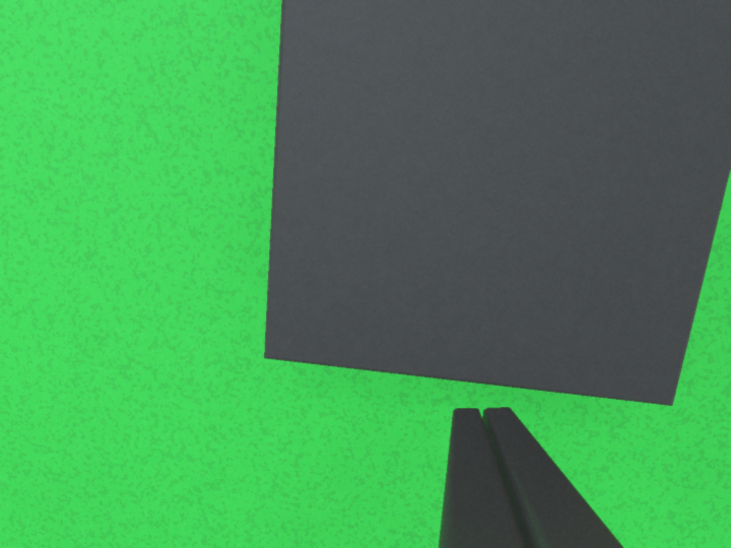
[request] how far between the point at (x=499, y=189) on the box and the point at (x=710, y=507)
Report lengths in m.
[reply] 0.099 m
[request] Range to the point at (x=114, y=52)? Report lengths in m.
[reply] 0.119 m
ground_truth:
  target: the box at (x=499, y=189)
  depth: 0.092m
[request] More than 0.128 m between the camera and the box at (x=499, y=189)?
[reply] No
